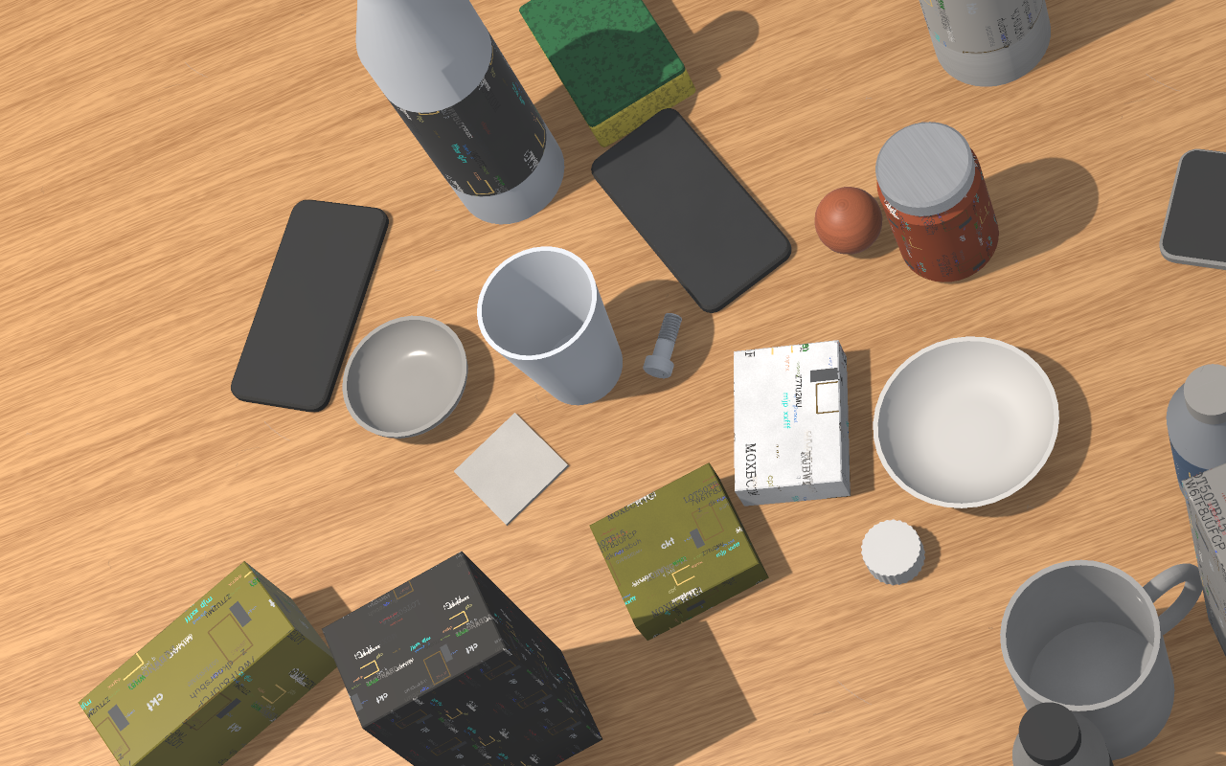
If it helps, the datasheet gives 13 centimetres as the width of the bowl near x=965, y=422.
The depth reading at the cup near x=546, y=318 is 176 centimetres.
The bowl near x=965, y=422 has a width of 13 centimetres.
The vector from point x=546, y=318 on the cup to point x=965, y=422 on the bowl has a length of 33 centimetres.
